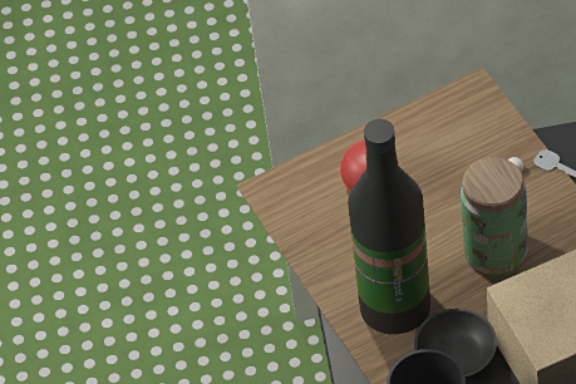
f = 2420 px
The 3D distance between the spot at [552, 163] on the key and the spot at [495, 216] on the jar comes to 0.19 m.
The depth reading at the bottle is 2.43 m.
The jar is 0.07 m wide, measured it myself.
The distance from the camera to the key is 2.82 m.
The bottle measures 0.08 m across.
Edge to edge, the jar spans 0.07 m.
